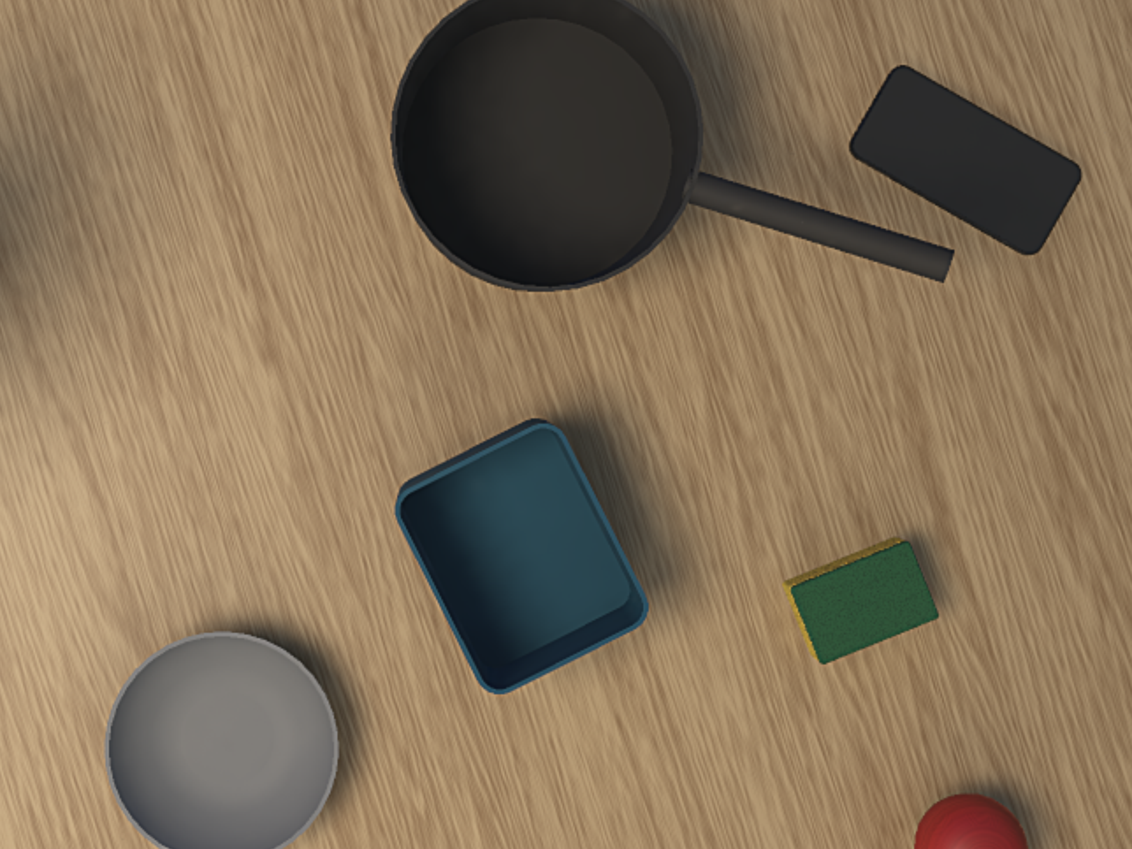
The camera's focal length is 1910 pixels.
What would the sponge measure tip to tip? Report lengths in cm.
9

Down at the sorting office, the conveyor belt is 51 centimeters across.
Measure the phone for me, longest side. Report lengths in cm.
15

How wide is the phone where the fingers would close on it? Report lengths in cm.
7

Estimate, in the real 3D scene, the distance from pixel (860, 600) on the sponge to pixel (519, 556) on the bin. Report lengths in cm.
23

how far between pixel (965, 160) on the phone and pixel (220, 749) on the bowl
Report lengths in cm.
66

